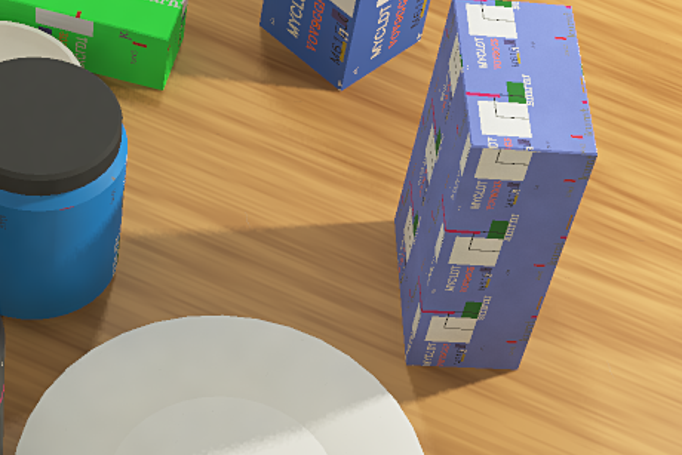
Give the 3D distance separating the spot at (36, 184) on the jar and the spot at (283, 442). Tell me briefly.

About 17.9 cm, straight-line.

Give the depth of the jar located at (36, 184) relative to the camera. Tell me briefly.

About 88.4 cm from the camera.

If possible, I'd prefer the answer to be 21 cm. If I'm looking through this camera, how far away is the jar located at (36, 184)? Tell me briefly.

It's about 88.4 cm away.

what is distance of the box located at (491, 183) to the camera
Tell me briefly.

Depth: 86.9 cm.

